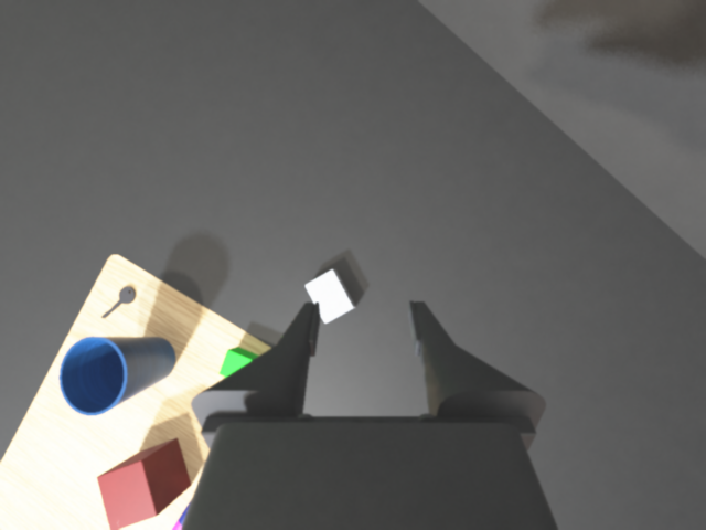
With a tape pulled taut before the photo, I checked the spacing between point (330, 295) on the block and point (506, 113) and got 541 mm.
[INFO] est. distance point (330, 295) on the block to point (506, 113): 541 mm
